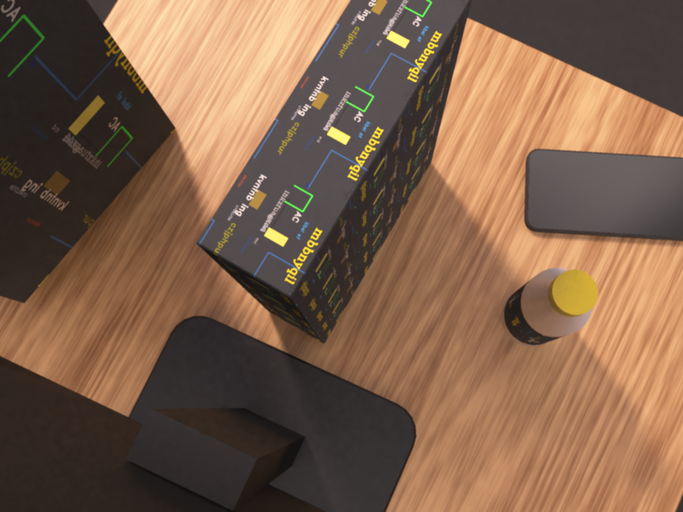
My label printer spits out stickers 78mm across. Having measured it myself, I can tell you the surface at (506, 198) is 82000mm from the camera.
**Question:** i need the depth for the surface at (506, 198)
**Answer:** About 662mm, going by the photo. Is 82000mm a typo?

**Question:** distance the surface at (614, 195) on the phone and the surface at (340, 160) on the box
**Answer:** 354mm

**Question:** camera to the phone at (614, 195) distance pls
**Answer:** 651mm

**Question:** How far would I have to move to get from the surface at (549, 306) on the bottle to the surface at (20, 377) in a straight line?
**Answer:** 337mm

